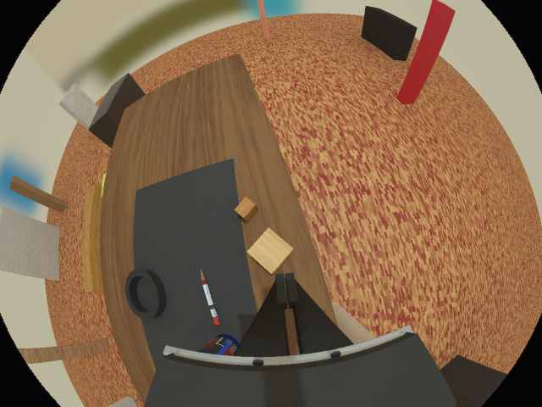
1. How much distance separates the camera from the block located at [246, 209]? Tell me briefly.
The block located at [246, 209] has a depth from the camera of 284 mm.
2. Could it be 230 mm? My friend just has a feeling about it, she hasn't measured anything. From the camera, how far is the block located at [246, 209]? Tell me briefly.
The depth of the block located at [246, 209] is 284 mm.
